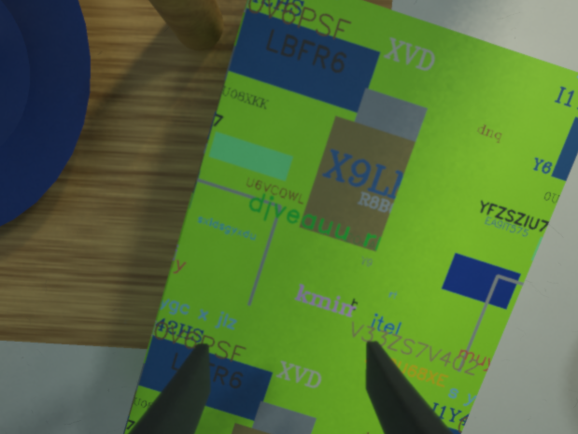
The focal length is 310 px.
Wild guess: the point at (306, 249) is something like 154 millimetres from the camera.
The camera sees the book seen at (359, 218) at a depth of 131 millimetres.
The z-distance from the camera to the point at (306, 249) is 133 millimetres.
